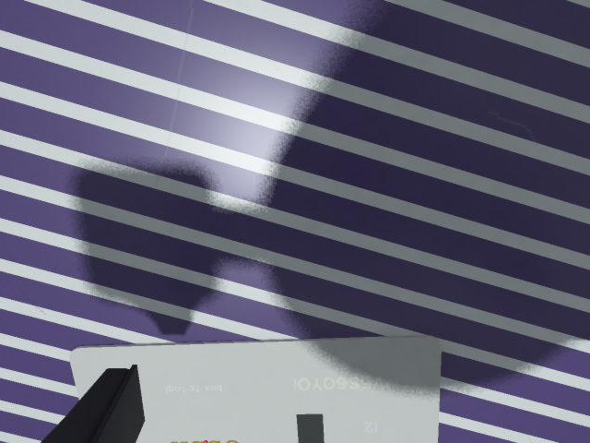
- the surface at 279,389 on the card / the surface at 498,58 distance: 86 mm
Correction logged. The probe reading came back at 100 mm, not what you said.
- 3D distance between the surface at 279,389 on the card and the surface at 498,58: 100 mm
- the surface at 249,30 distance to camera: 117 mm
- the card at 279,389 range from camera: 147 mm
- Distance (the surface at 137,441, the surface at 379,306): 80 mm
